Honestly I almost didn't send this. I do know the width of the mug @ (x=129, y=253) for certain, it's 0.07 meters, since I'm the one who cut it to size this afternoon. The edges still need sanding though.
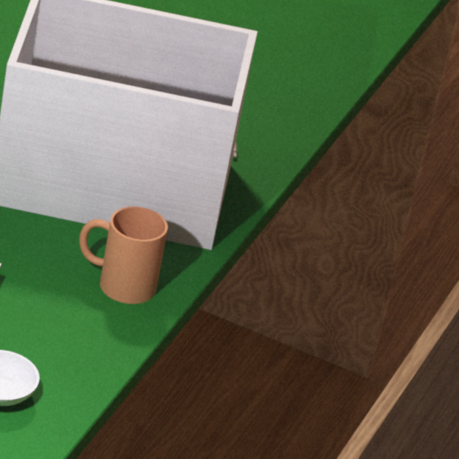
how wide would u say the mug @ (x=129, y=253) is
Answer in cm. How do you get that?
True size = 7.0 cm (given)
No estimate is needed, so the answer is 7.0 cm.
